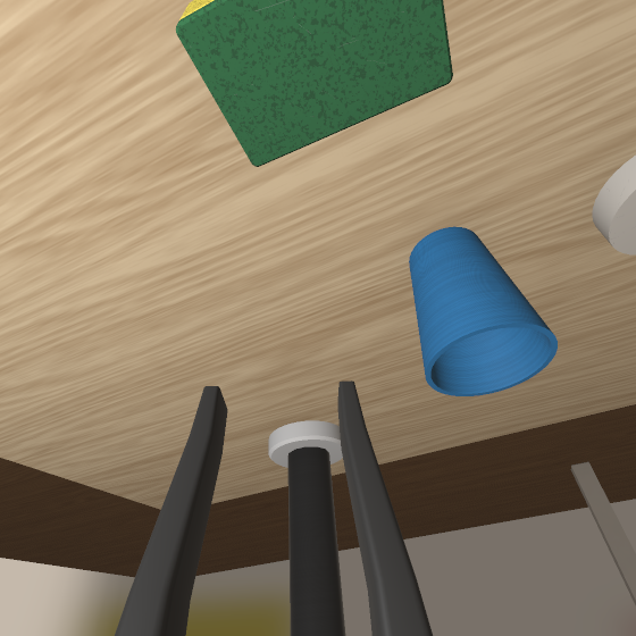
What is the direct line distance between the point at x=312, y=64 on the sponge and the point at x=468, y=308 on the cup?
About 12.7 centimetres.

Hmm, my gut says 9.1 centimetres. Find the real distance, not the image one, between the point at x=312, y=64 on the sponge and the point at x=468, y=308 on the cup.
About 12.7 centimetres.

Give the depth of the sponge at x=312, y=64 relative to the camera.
About 14.8 centimetres.

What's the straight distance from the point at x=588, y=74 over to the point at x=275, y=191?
About 15.9 centimetres.

